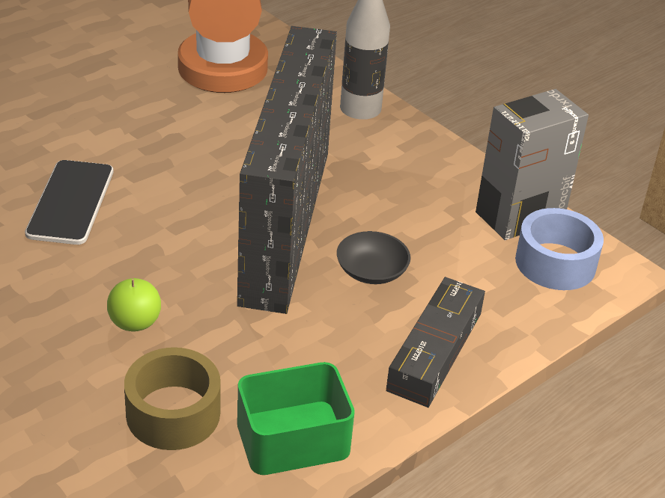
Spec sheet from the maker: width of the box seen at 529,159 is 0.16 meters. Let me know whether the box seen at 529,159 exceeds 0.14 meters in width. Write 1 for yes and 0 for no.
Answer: 1
